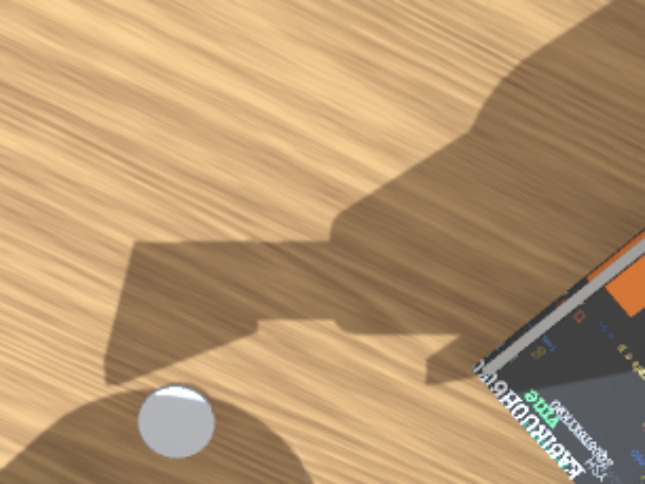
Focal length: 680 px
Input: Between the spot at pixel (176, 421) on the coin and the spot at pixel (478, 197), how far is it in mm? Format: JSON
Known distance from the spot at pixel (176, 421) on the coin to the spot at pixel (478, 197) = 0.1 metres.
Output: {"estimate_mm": 100}
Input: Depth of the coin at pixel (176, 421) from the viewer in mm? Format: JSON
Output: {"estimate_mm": 182}
